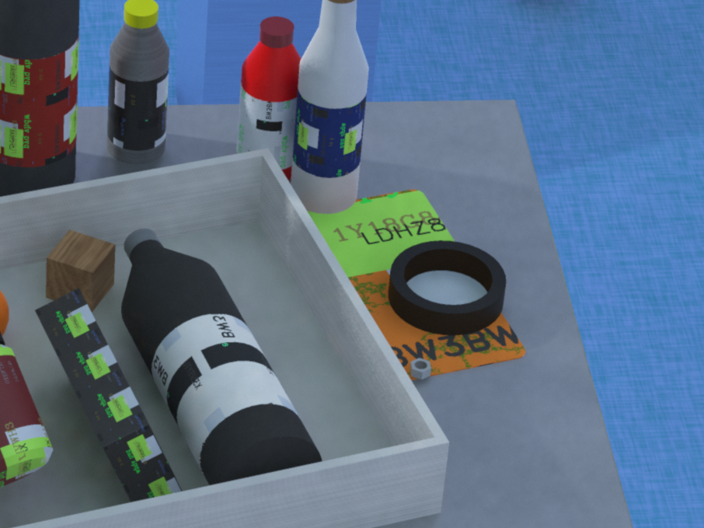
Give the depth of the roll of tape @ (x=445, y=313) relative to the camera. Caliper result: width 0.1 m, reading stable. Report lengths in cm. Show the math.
Real span = 10.0 cm (as stated)
Edges: (389, 280), (503, 295)
Span in pixels = sqrt((503 - 389)**2 + (295 - 280)**2) = 115 px
Focal length ~ 3270 px
Depth = focal length * real span / span in pixels = 3270 * 10.0 / 115 = 284.3 cm
